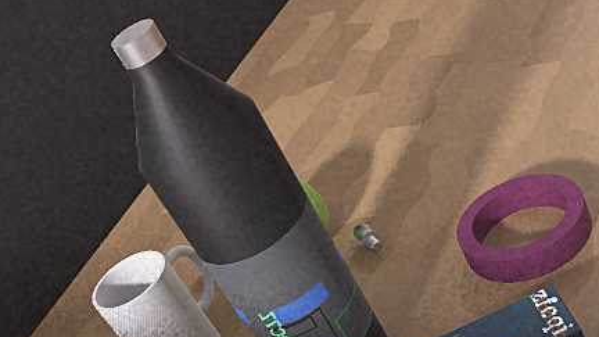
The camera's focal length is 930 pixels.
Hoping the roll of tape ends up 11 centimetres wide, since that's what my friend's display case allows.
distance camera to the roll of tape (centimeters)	69.7
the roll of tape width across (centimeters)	9.9
